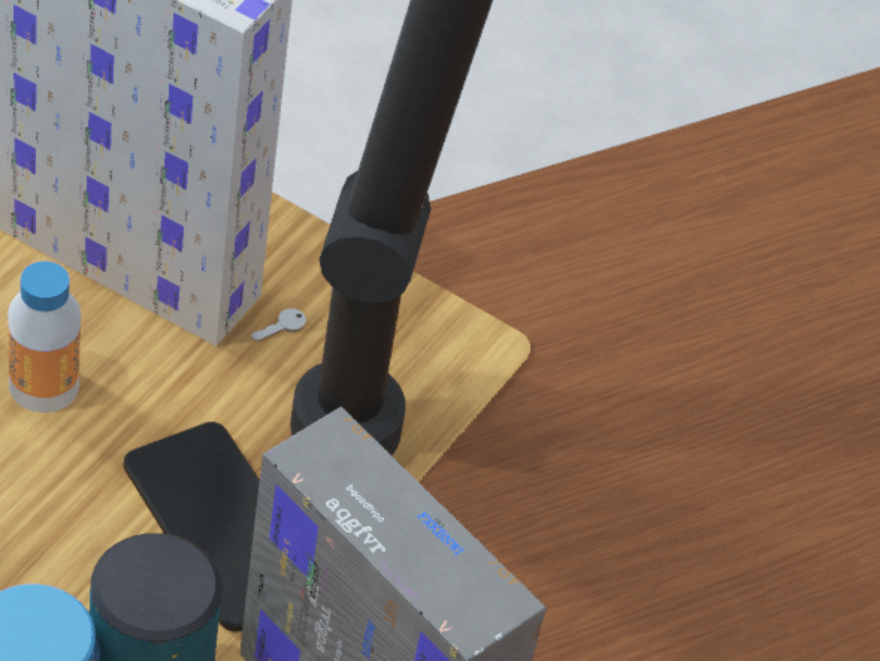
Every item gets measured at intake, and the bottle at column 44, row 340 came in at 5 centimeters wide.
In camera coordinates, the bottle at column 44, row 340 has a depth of 188 centimeters.
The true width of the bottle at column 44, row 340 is 5 centimeters.
